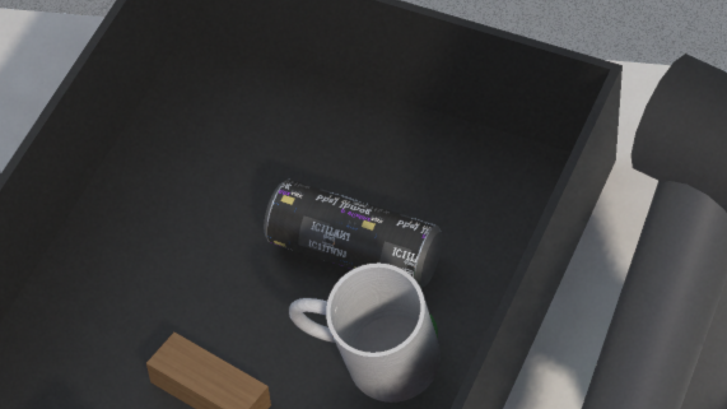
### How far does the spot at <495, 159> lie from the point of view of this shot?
It's 180.4 cm away.

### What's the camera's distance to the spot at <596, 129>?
168.2 cm or so.

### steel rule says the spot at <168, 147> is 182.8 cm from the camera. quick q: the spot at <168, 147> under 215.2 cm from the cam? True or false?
True

